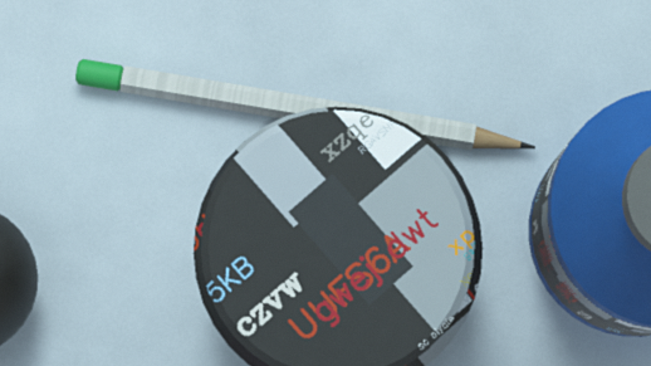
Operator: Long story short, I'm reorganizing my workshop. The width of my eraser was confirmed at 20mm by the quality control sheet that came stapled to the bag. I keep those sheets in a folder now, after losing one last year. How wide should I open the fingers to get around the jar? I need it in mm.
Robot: Approx. 74mm.
